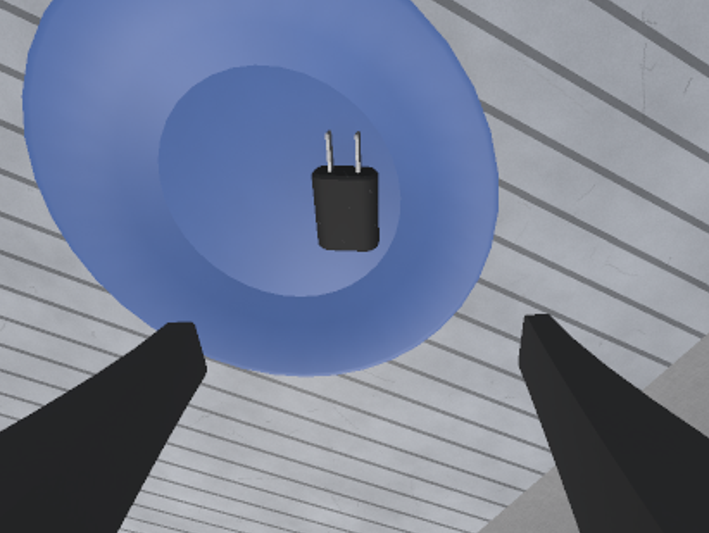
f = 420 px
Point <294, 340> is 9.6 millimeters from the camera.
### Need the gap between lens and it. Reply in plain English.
About 249 millimeters, going by the photo. Is 9.6 millimeters a typo?

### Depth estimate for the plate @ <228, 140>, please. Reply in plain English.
Maybe 204 millimeters.

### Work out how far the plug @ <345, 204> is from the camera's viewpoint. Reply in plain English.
Close to 193 millimeters.

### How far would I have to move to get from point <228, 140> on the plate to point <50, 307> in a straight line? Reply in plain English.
Estimated: 171 millimeters.

